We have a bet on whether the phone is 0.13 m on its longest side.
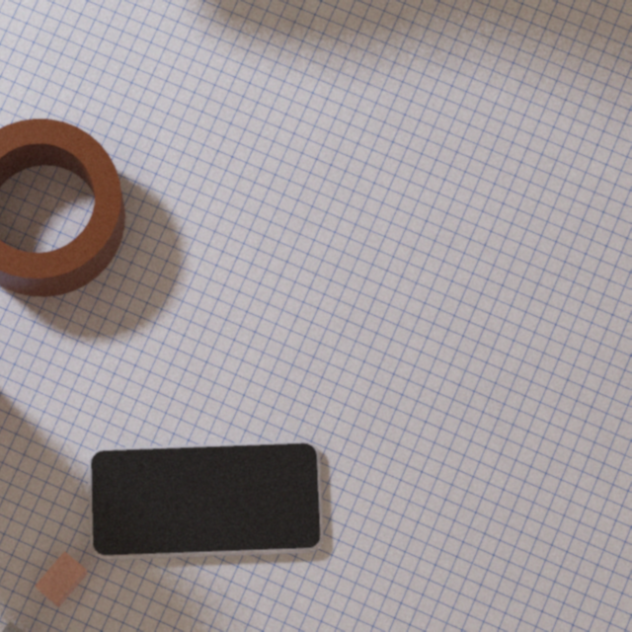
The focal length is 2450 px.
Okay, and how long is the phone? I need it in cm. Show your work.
Distance ≈ 161.3 cm
Edge pixels: (89, 504), (321, 496)
Size in pixels = sqrt((321 - 89)^2 + (504 - 496)^2) = 232 px
Physical size = distance * size in pixels / focal length = 161.3 * 232 / 2450 = 15.3 cm
